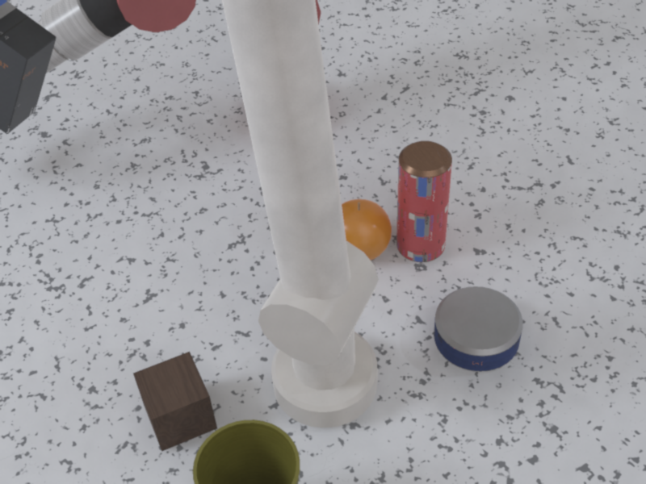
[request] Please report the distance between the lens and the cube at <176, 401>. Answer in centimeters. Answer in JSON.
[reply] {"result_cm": 82}
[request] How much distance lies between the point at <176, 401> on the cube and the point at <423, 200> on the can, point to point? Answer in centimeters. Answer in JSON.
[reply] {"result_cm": 31.1}
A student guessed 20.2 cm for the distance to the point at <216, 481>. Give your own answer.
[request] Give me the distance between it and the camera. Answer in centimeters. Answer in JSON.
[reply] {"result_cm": 75.9}
